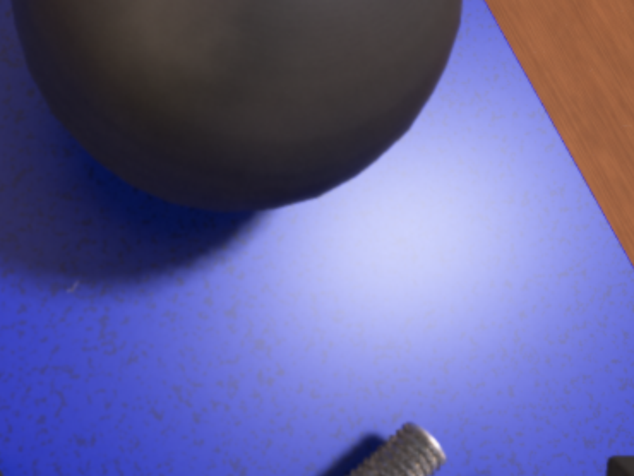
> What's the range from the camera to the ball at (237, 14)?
roughly 84mm
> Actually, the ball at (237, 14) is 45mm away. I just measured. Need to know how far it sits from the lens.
45mm
